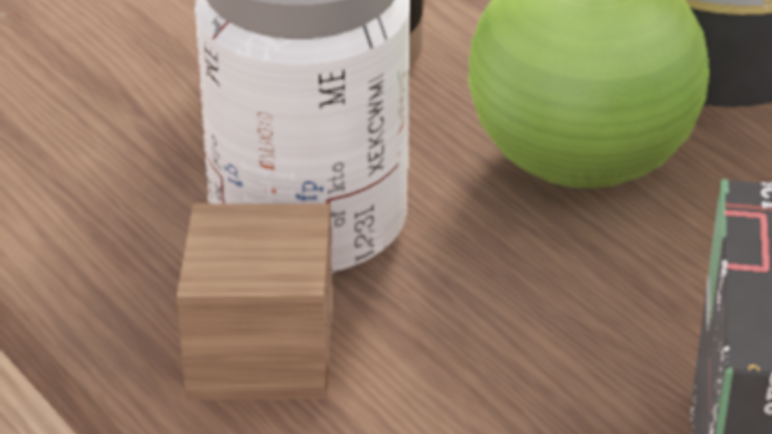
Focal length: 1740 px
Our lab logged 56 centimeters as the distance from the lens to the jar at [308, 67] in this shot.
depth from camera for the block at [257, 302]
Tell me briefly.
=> 54.4 centimeters from the camera.
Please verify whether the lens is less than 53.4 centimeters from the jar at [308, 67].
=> no
